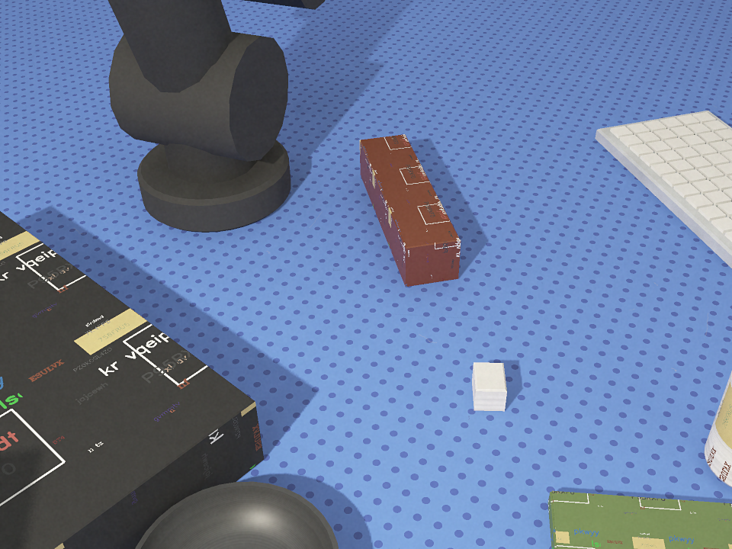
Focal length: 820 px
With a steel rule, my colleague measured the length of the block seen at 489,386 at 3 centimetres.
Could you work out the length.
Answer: 3 centimetres
